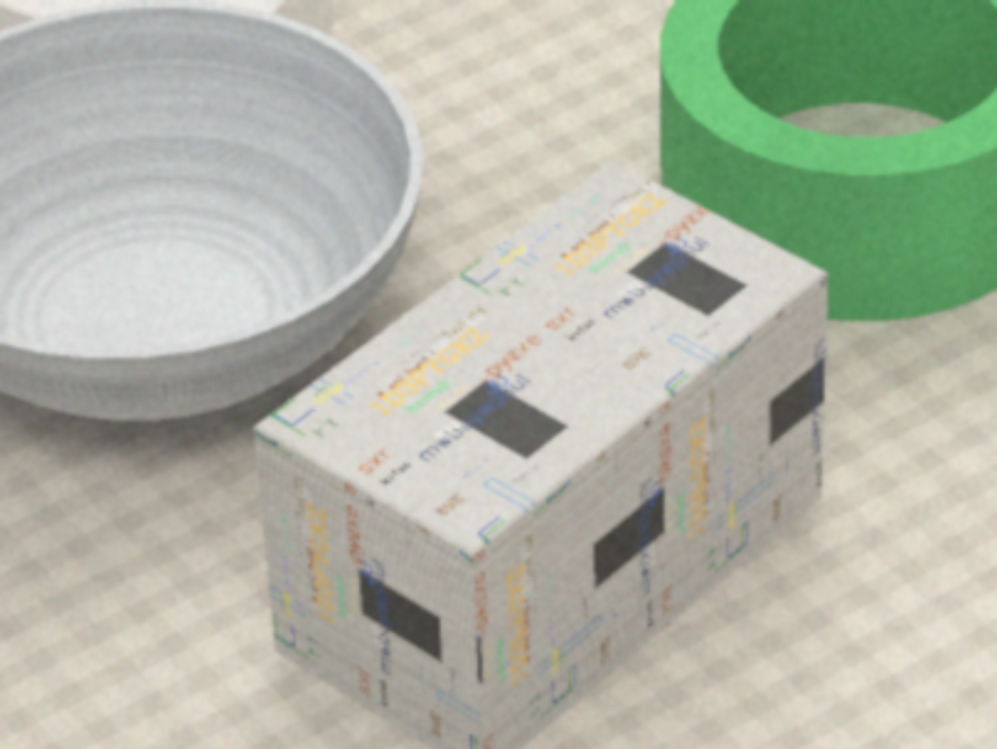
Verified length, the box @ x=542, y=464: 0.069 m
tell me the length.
From what you told me, 0.069 m.
